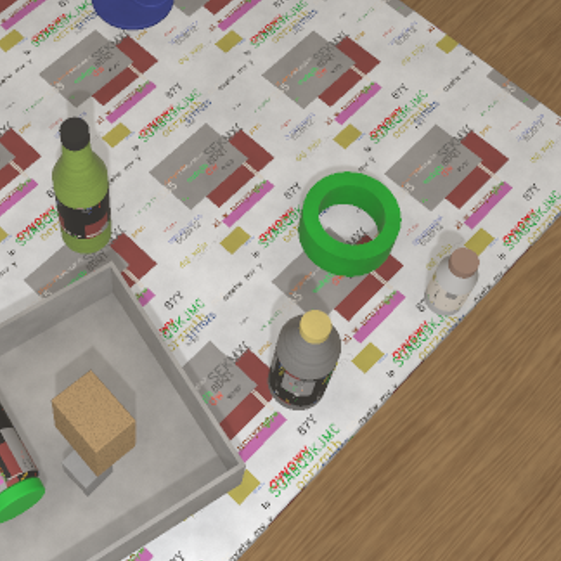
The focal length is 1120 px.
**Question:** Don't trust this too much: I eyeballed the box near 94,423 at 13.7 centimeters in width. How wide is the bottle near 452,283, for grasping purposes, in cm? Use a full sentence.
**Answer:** Width-wise, the bottle near 452,283 comes in at 4.3 cm.

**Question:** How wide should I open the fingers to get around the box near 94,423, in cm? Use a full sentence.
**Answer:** The box near 94,423 measures 6.4 cm across.

